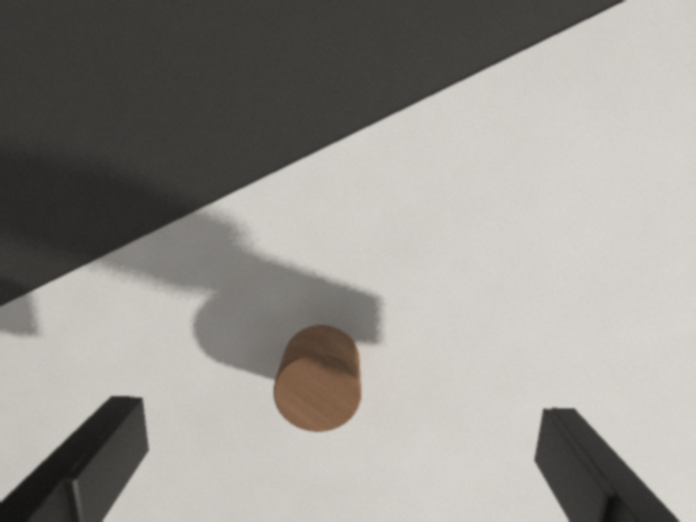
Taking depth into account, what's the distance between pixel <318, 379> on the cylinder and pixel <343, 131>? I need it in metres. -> 0.077 metres
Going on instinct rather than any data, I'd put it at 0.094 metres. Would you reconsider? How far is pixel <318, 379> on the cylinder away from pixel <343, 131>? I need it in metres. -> 0.077 metres
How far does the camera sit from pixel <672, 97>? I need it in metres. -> 0.128 metres
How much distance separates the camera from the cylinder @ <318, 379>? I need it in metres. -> 0.126 metres
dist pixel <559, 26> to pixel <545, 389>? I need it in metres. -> 0.119 metres
